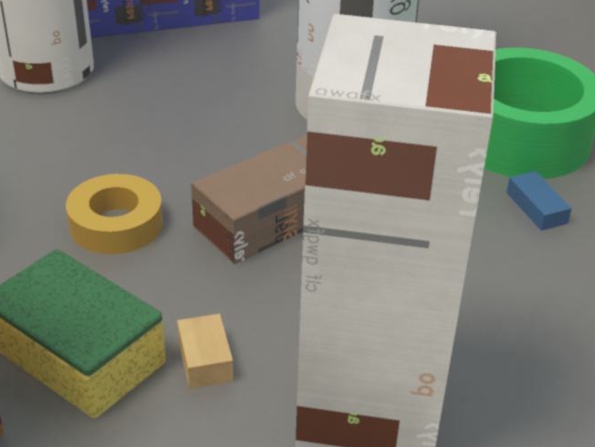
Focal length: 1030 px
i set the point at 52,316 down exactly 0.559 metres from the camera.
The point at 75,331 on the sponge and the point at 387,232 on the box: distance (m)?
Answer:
about 0.2 metres
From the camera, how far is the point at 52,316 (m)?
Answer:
0.559 metres
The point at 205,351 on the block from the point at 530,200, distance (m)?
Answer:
about 0.257 metres
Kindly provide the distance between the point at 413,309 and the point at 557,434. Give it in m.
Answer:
about 0.147 metres
